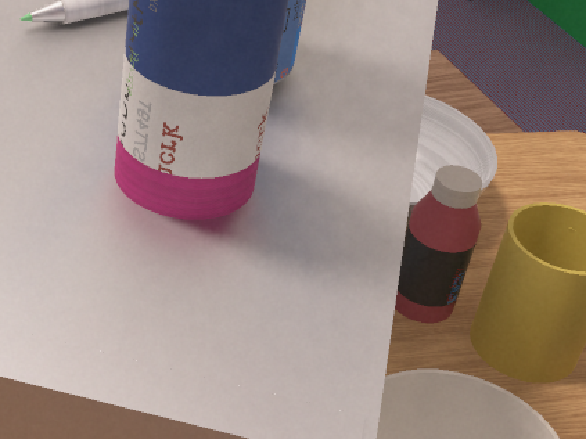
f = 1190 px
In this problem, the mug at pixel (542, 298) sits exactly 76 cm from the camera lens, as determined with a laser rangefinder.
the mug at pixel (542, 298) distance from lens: 76 cm
